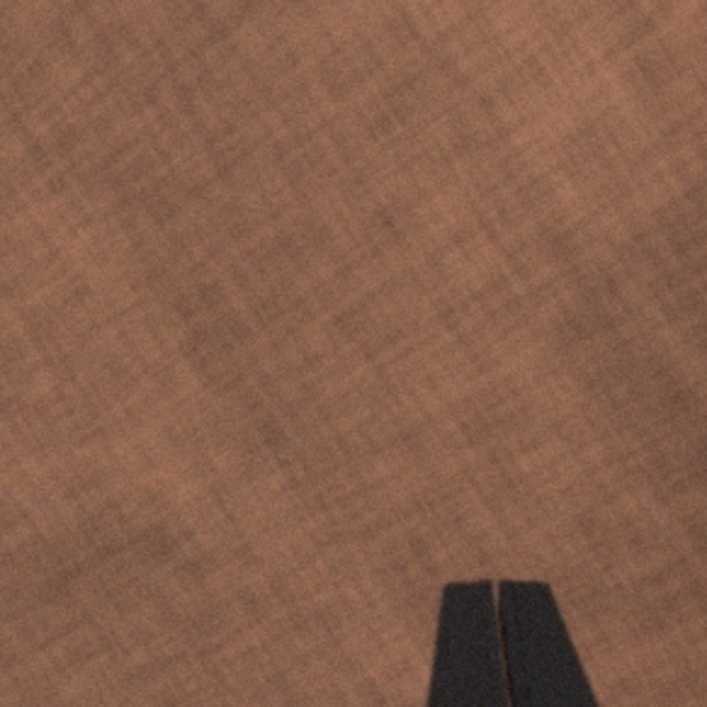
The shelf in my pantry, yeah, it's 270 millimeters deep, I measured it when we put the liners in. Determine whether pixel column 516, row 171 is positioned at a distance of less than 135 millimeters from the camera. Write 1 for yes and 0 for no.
0
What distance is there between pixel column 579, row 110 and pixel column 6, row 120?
about 122 millimeters
